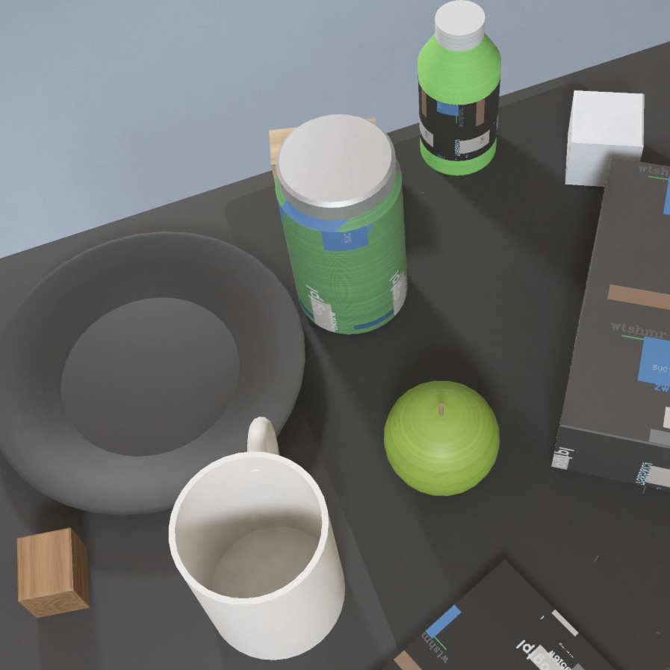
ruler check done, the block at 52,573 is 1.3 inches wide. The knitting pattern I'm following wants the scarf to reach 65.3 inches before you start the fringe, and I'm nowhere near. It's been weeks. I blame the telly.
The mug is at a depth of 20.3 inches.
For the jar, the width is 2.3 inches.
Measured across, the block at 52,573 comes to 1.3 inches.
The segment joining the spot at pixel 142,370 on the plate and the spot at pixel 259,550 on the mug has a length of 4.8 inches.
